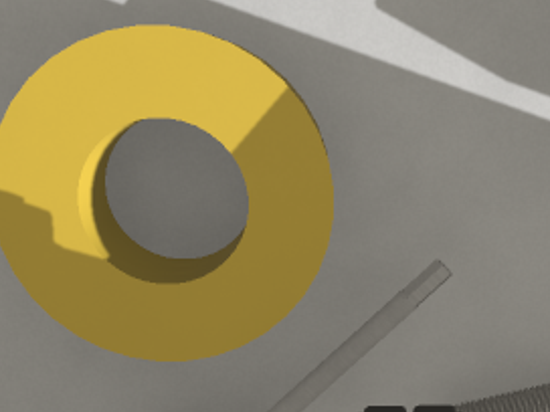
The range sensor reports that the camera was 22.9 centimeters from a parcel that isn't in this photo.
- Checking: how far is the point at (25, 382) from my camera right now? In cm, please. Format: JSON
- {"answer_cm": 16.8}
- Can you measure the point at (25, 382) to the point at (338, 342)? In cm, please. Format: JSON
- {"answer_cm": 7.2}
